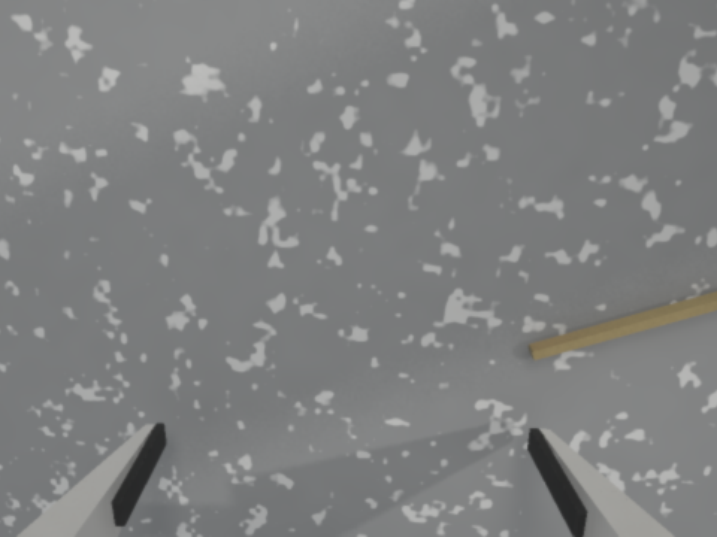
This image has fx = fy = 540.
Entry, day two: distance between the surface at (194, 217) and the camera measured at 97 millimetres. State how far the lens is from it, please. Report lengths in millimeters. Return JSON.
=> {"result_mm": 97}
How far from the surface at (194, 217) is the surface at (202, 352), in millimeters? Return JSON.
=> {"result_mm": 27}
